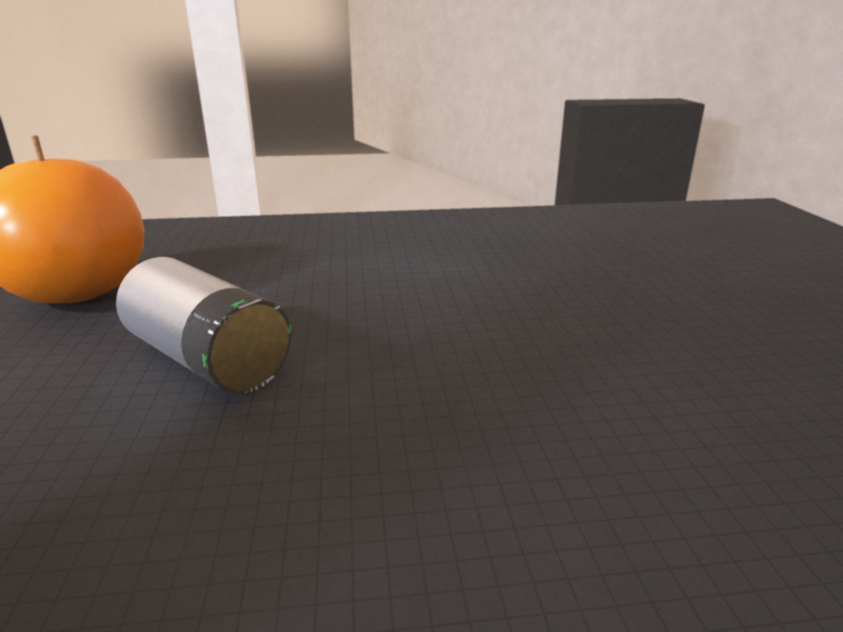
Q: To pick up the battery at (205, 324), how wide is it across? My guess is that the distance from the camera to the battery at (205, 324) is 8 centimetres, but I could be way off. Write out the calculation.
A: Distance from the camera ≈ 20.1 cm
Edge pixels: (183, 365), (221, 279)
Size in the image = √((221 − 183)² + (365 − 279)²) = 94 px
Focal length ≈ 600 px
Real size = distance from the camera × size in the image / focal length = 20.1 × 94 / 600 = 3.1 cm
